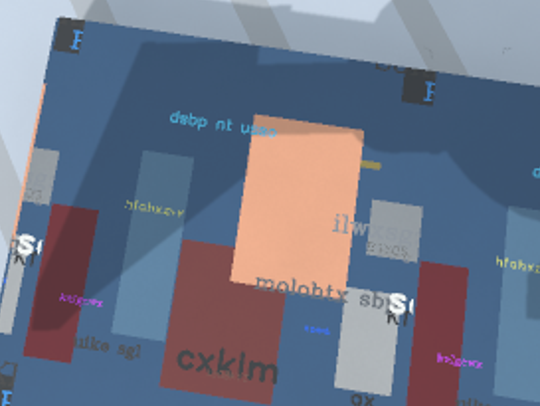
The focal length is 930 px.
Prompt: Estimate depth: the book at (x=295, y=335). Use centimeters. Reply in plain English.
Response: About 22.2 centimeters.

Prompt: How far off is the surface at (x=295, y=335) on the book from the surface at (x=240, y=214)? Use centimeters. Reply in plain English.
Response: It comes to 3.1 centimeters.

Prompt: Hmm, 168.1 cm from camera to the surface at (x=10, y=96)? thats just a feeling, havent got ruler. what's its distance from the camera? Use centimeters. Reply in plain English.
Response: 24.9 centimeters, roughly.

